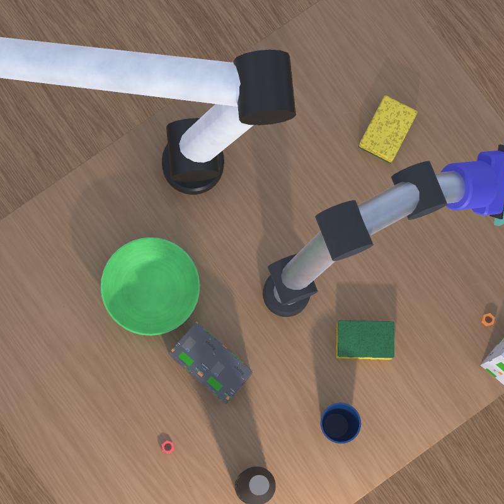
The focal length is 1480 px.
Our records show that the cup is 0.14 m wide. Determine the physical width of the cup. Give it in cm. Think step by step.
Real size = 14.0 cm (your figure)
There's nothing to calculate: the width is 14.0 cm.
